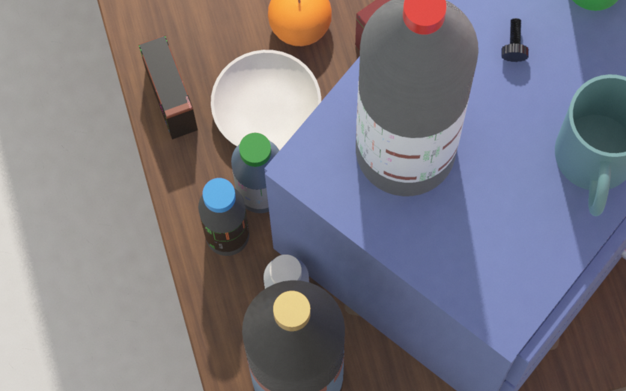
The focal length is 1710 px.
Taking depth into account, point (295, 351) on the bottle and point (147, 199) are 1.15 m apart.
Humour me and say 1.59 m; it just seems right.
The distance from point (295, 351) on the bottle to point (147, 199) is 1.15 m.
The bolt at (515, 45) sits 1.5 m from the camera.
